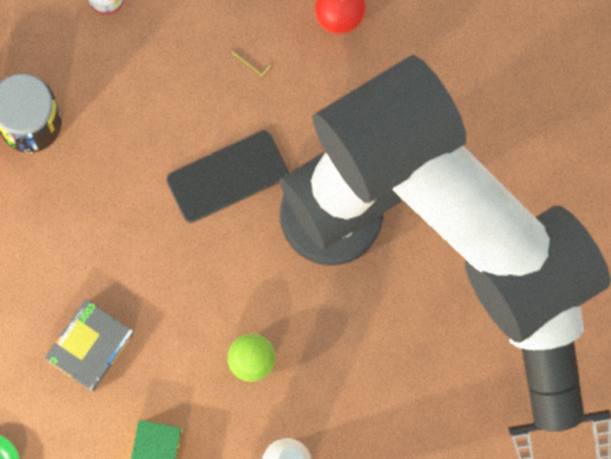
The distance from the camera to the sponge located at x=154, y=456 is 2.03 metres.
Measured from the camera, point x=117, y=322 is 2.07 metres away.
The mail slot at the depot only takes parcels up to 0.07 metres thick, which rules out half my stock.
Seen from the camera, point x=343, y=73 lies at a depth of 2.18 metres.
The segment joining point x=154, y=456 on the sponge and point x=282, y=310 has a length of 0.26 metres.
